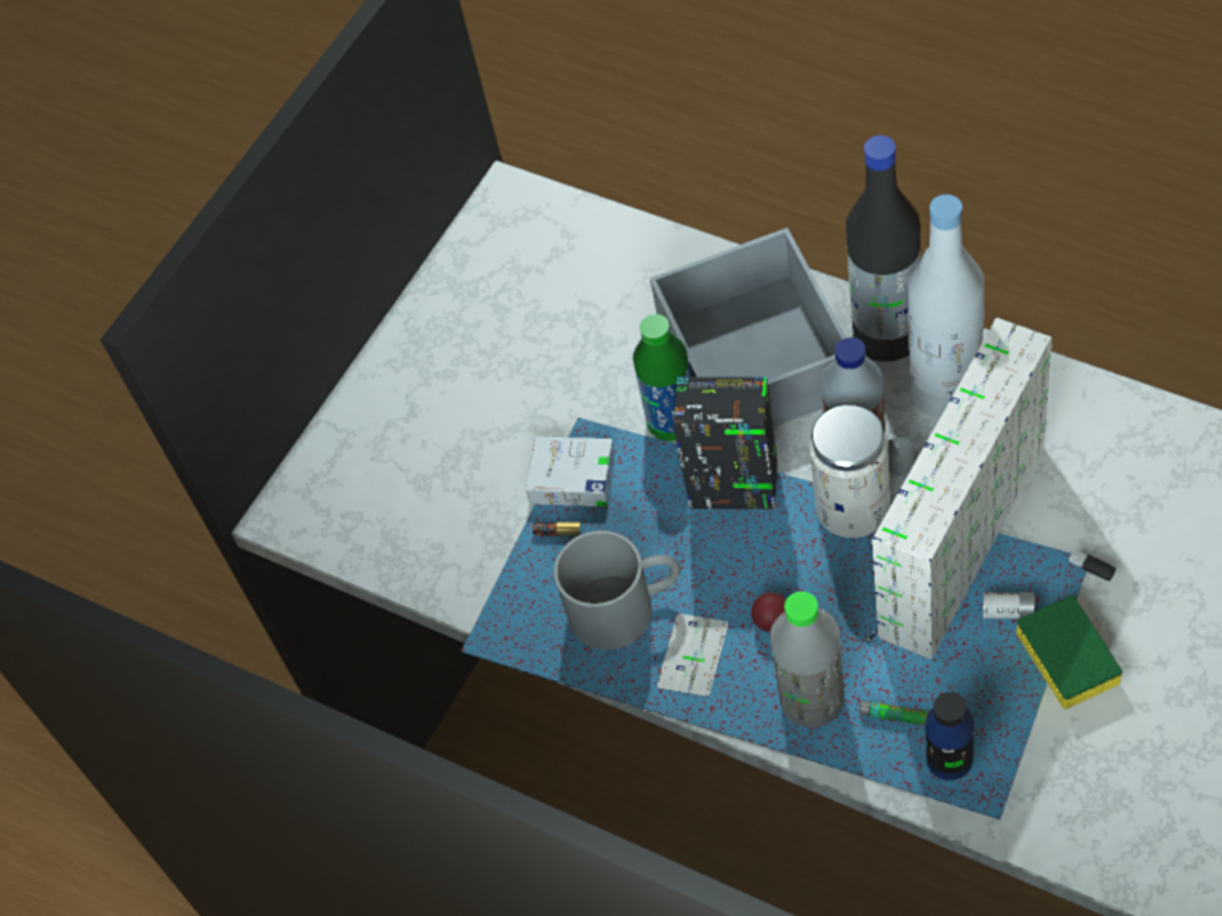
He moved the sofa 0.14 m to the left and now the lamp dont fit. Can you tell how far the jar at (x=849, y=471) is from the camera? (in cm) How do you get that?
True size ≈ 7.5 cm
Endpoints: (812, 475), (888, 467)
Apparent size = √((888 - 812)² + (475 - 467)²) = 76 px
Focal length ≈ 2120 px
Depth = focal length × true size / apparent size = 2120 × 7.5 / 76 = 209.2 cm
